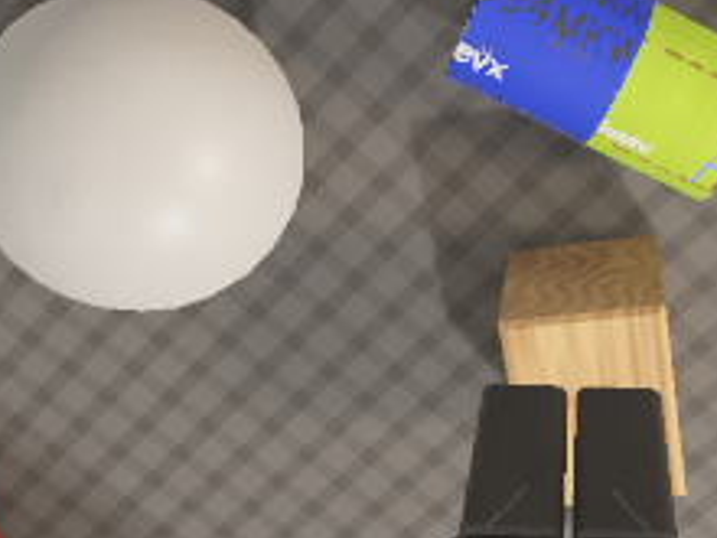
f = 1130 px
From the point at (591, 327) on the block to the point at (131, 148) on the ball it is 10 cm.
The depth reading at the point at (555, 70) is 22 cm.
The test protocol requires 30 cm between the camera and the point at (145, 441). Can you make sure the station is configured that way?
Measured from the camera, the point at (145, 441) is 32 cm away.
